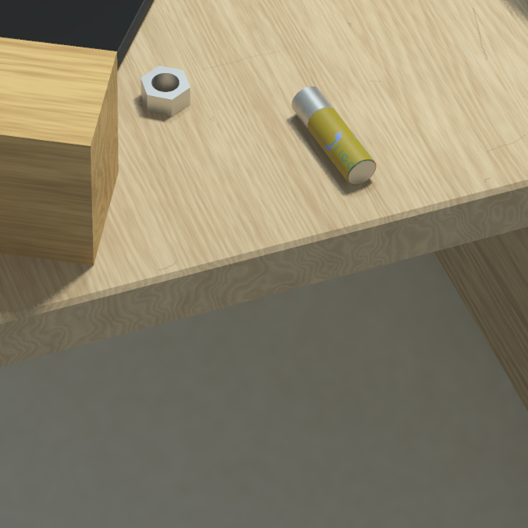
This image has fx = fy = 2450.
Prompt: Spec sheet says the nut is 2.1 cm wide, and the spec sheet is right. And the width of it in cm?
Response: 2.1 cm

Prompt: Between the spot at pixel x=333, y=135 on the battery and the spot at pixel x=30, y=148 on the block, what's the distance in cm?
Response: about 14.4 cm

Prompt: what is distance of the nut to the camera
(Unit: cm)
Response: about 105.7 cm

